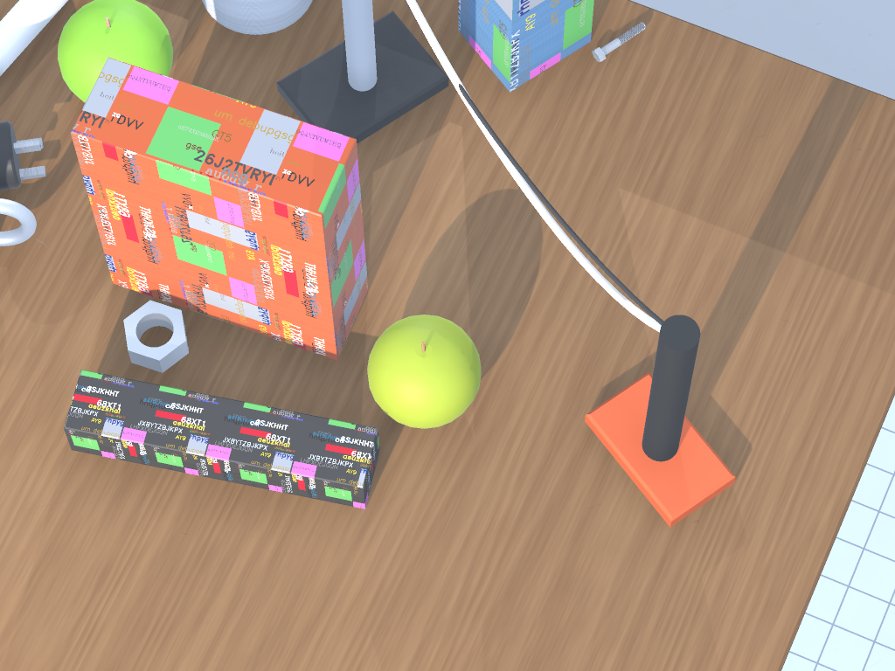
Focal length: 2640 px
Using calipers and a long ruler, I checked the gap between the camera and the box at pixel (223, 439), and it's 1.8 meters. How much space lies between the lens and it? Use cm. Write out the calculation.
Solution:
Distance ≈ 180.0 cm (as stated)
No estimate is needed, so the answer is 180.0 cm.
